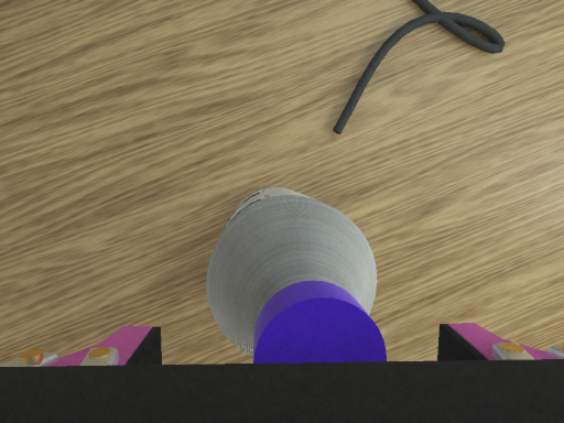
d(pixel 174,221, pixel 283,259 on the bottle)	18 cm.
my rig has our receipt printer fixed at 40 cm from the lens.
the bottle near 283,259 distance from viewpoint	11 cm.
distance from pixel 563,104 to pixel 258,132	24 cm.
